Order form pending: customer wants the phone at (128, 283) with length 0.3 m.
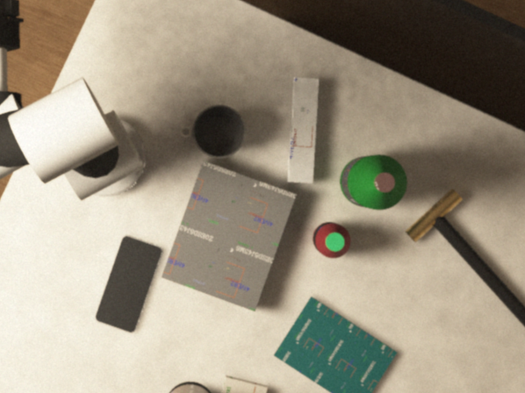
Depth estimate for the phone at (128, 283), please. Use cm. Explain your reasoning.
Actual span ≈ 15.8 cm
Edge pixels: (113, 327), (143, 240)
Apparent span = √((143 − 113)² + (327 − 240)²) = 92 px
Focal length ≈ 1450 px
Distance from the camera = focal length × actual span / apparent span = 1450 × 15.8 / 92 = 249.0 cm
